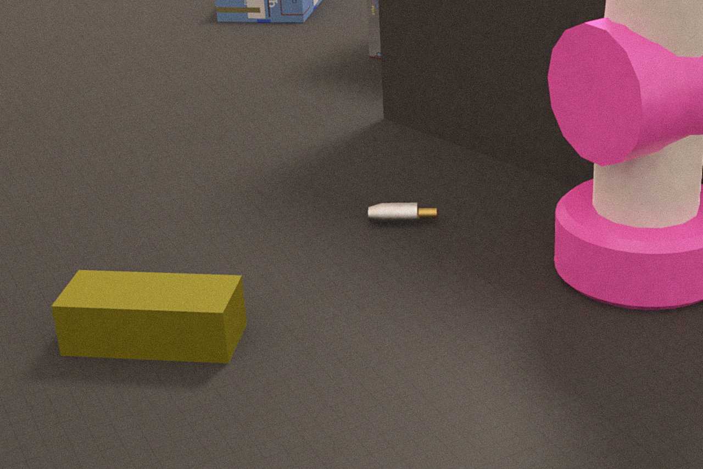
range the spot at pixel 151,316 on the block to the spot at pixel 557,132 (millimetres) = 263
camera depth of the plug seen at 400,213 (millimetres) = 634
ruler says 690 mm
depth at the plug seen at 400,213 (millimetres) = 690
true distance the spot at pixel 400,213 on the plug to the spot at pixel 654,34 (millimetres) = 196
